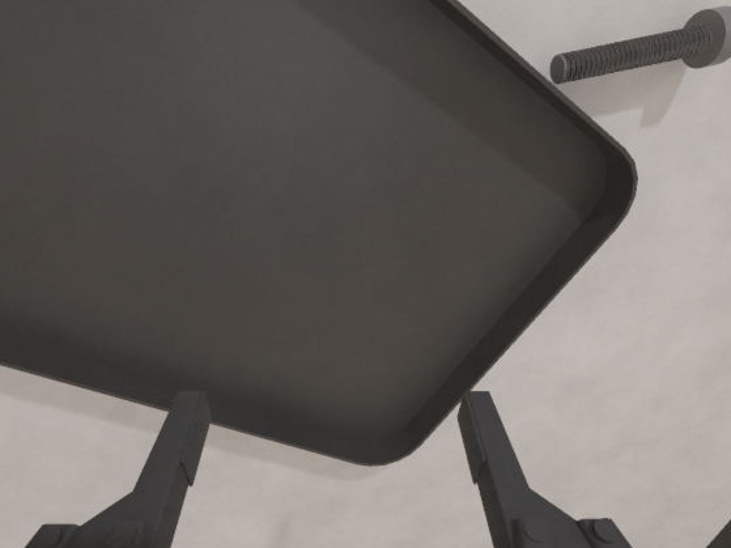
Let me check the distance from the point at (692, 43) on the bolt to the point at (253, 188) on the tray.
19.5 centimetres.
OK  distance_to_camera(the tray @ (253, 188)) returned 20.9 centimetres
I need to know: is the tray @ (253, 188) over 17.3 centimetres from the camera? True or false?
True.
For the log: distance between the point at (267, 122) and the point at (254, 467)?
23.5 centimetres.
